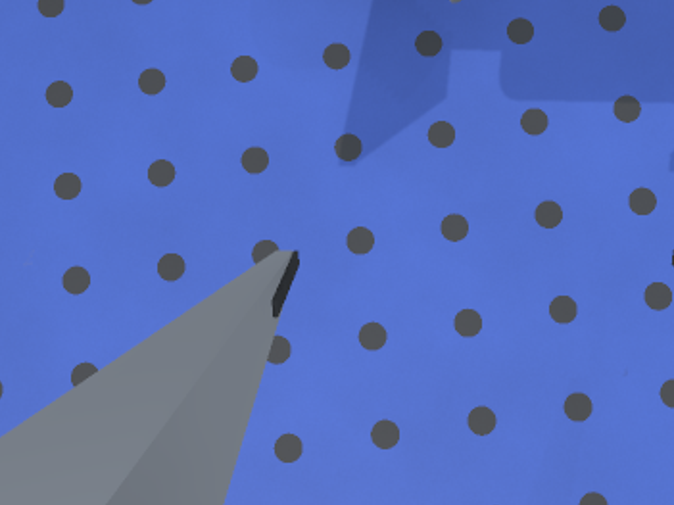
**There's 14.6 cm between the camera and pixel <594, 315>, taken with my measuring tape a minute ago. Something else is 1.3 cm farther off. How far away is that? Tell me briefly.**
Going by the figure you gave, it's 15.9 cm.

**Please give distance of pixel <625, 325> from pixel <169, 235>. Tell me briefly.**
A straight line from pixel <625, 325> to pixel <169, 235> would be 10.6 cm long.

